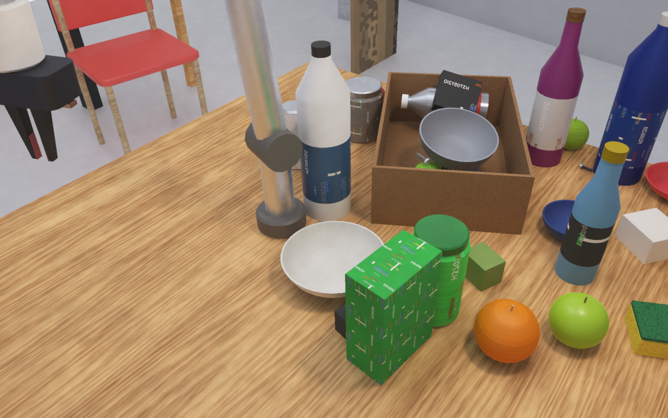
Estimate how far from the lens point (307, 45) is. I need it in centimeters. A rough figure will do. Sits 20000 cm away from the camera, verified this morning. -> I think there's been a mix-up: it looks like 355 cm, not 20000 cm.
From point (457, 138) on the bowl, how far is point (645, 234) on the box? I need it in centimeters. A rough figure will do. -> 37 cm.
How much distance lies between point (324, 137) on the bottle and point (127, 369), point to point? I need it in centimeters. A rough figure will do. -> 45 cm.
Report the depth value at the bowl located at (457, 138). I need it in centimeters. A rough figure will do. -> 107 cm.
